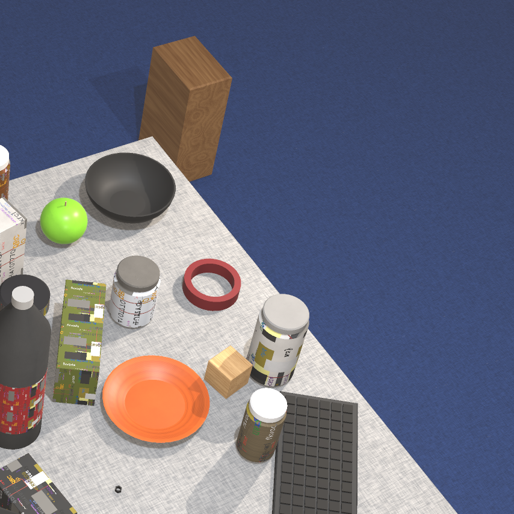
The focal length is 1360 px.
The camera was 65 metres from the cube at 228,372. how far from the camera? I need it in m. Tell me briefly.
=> It looks closer to 2.17 metres, so I'd double-check that 65 metres.
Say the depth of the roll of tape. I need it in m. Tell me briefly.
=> That's 2.31 metres.
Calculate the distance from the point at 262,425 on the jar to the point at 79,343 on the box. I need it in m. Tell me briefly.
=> 0.31 metres
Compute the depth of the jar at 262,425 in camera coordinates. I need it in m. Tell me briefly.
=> Looks like 2.05 metres.
